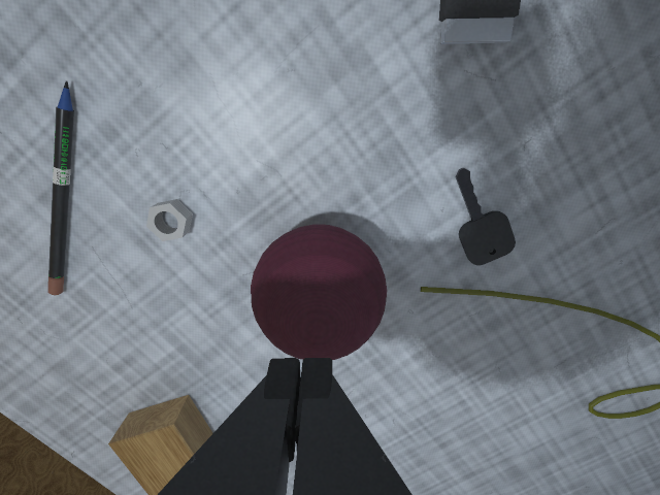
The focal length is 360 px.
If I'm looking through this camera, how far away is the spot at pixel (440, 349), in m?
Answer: 0.231
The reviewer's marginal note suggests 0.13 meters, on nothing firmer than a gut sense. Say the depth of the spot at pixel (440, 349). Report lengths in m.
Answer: 0.231
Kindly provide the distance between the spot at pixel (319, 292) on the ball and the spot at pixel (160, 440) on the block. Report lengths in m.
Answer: 0.163
